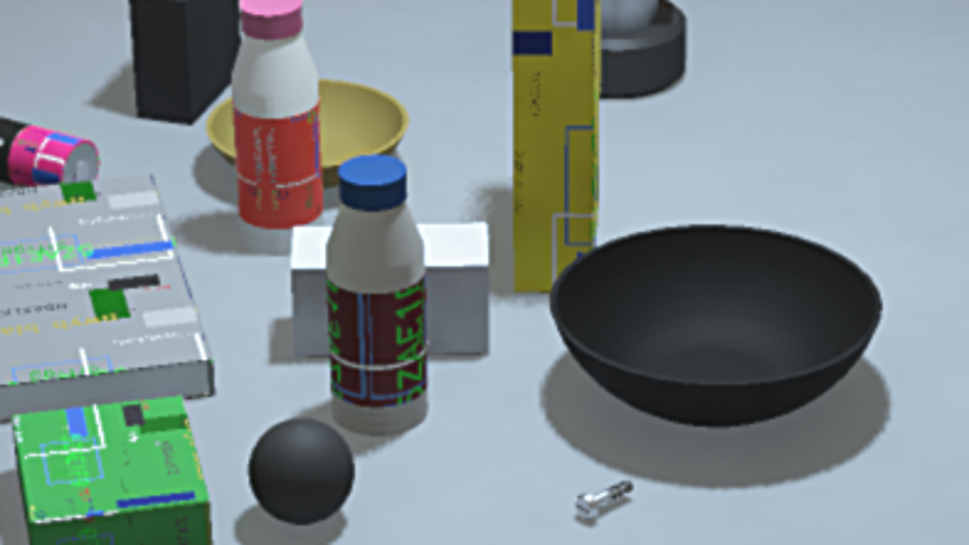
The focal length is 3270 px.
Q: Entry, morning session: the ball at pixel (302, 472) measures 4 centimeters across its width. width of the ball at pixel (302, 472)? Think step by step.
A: Physical size: about 4.0 cm (your figure)
No estimate is needed, so the answer is 4.0 cm.
